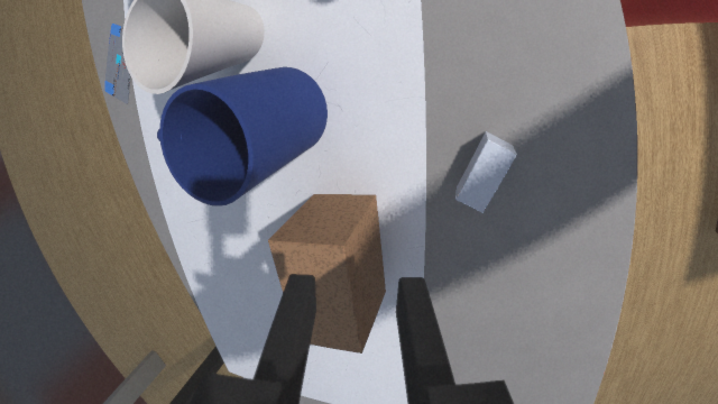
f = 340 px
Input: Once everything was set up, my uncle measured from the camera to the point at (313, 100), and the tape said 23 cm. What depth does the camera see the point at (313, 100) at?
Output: 23 cm
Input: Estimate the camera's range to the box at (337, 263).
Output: 20.9 cm
